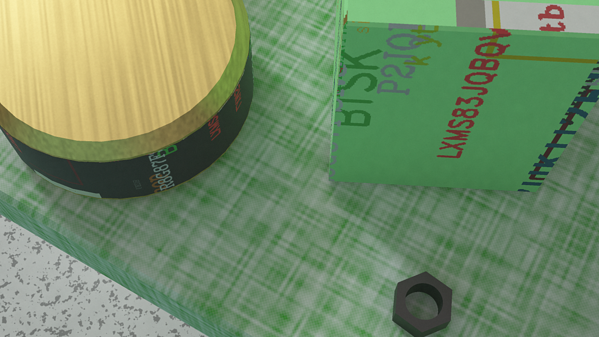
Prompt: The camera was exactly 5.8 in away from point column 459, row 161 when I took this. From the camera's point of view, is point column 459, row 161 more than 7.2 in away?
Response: no

